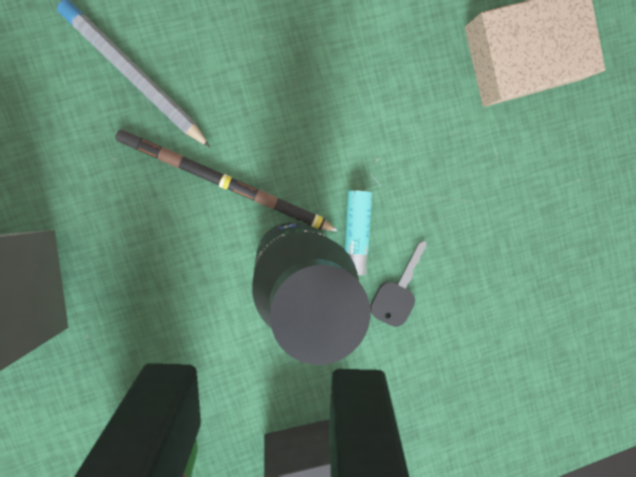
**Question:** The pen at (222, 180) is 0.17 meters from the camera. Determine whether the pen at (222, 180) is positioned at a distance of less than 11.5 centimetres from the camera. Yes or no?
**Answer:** No.

